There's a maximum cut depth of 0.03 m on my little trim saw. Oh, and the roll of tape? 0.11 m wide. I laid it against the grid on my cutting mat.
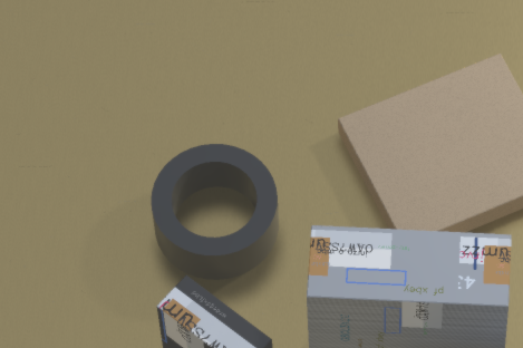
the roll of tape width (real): 0.11 m
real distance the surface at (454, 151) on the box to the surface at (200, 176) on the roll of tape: 0.23 m
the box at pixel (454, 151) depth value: 2.84 m
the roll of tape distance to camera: 2.82 m
